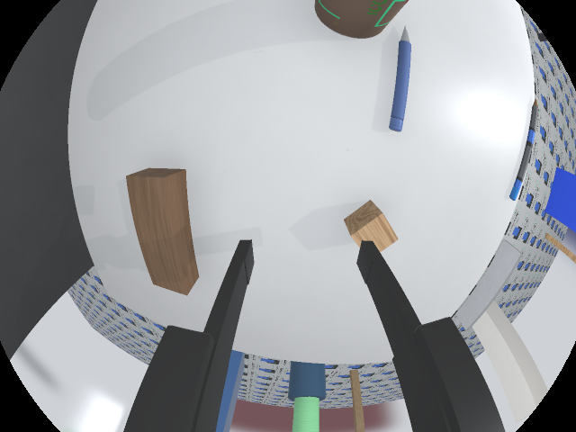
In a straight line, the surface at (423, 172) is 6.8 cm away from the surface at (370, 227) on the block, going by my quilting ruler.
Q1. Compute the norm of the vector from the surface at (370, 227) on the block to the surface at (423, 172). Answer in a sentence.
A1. It's 6.8 cm.

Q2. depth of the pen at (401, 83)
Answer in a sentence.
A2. It's 9.5 cm away.

